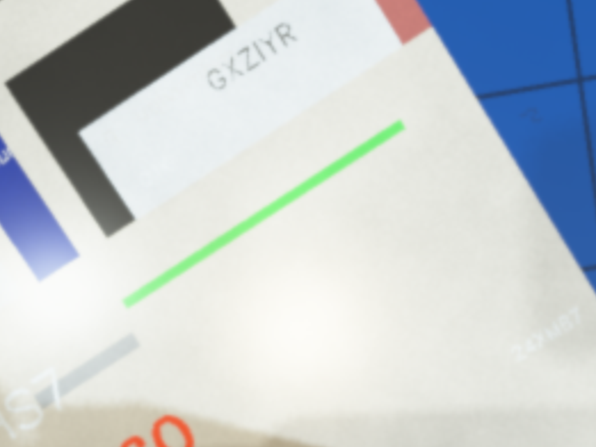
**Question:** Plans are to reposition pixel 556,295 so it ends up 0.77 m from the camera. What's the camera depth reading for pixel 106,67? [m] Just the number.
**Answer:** 0.149

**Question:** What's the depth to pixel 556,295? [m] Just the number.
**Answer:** 0.143

